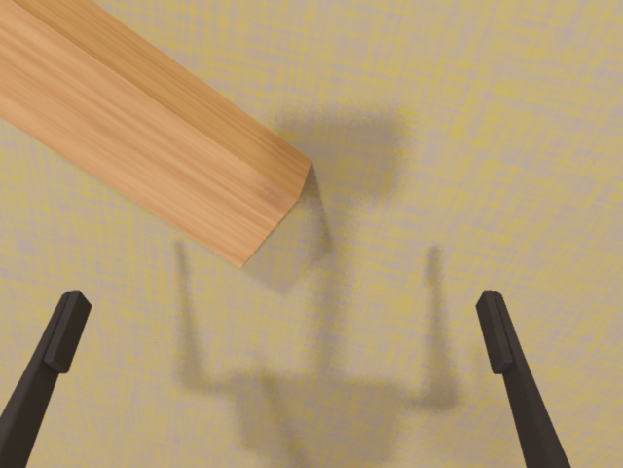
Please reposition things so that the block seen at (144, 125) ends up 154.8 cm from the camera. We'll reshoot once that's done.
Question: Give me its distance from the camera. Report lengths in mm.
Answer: Approx. 139 mm.

